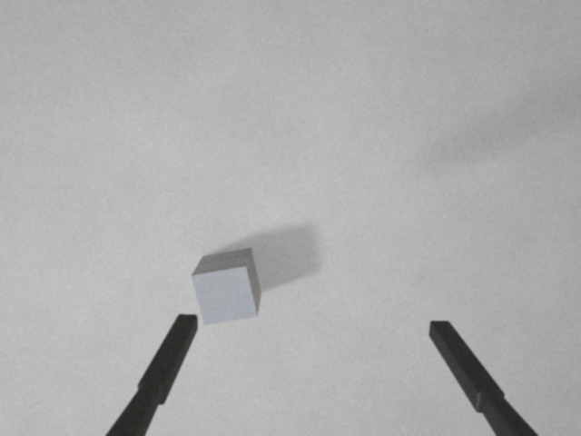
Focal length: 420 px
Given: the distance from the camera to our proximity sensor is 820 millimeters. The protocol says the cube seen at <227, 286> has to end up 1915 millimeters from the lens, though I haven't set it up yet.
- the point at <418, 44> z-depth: 219 millimeters.
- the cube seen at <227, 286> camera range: 222 millimeters.
